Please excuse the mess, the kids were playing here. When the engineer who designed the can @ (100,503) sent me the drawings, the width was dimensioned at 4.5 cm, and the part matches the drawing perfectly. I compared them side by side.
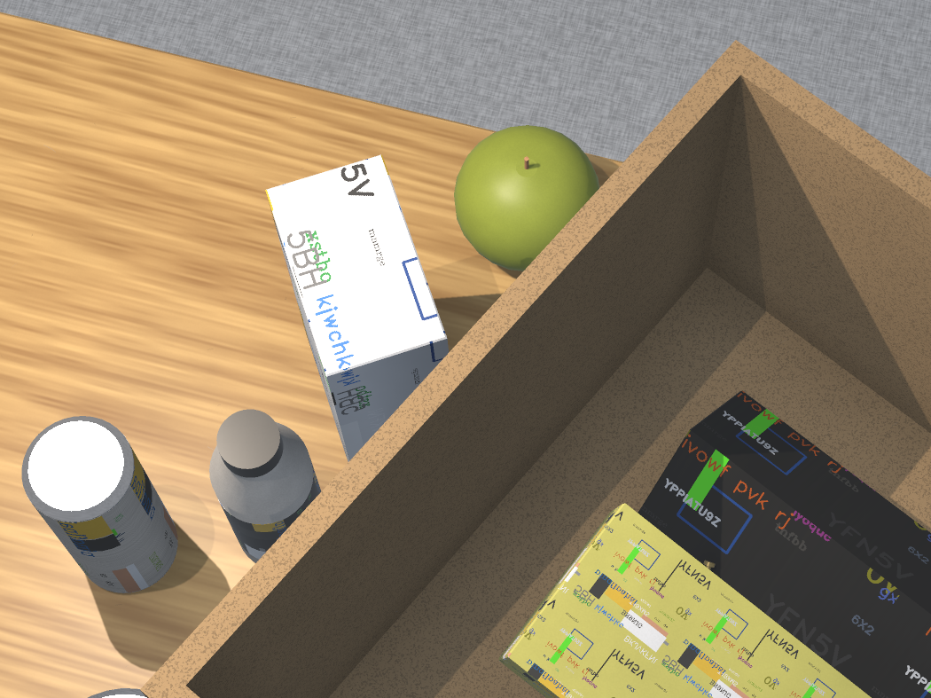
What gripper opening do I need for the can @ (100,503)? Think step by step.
Actual size ≈ 4.5 cm (your figure)
There's nothing to calculate: the width is 4.5 cm.
